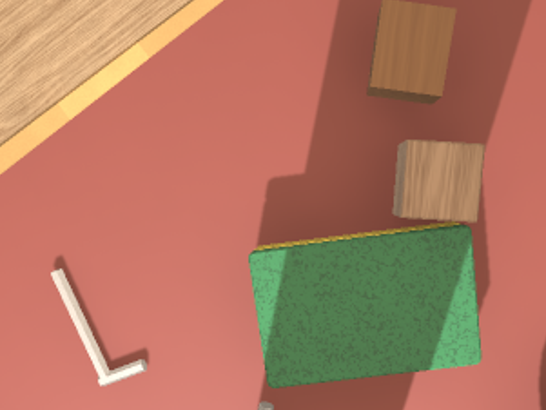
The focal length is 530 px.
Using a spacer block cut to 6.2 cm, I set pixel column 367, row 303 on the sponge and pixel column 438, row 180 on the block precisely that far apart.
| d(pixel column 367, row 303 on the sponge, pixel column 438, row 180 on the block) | 6.2 cm |
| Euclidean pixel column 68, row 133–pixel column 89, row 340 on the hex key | 10 cm |
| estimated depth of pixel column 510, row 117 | 24.4 cm |
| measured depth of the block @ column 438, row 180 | 21.7 cm |
